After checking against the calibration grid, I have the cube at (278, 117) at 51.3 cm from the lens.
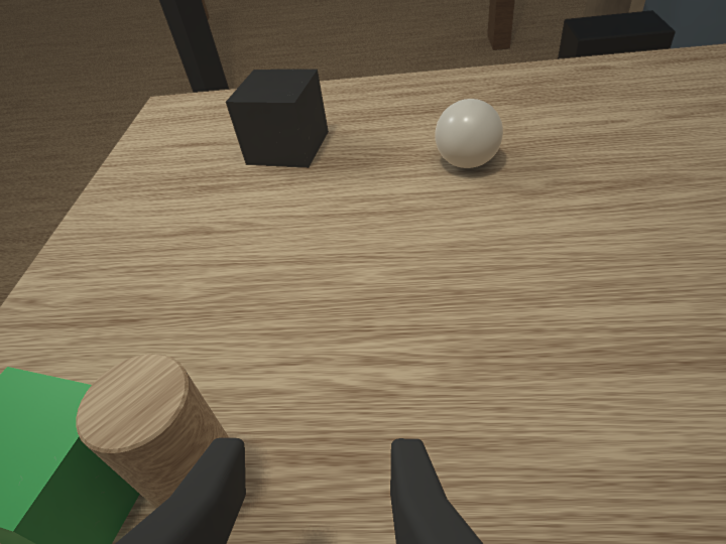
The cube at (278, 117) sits 51.3 cm from the camera.
